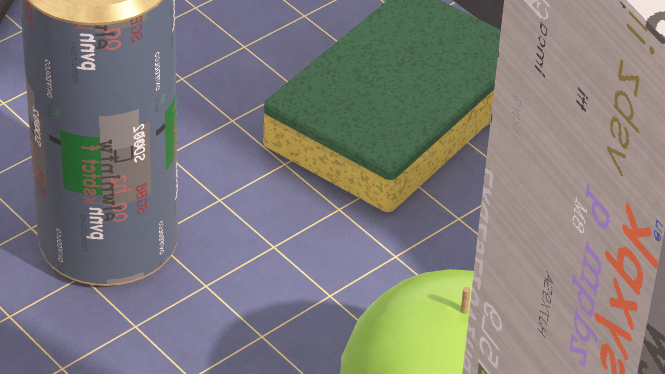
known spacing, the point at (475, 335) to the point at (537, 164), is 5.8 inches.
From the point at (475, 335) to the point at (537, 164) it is 5.8 inches.
